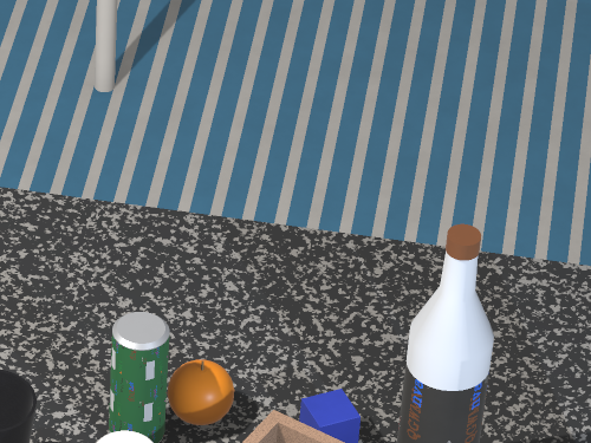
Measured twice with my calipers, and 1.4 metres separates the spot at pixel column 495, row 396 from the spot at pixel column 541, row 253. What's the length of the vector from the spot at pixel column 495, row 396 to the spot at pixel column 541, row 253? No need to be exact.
1.4 metres.

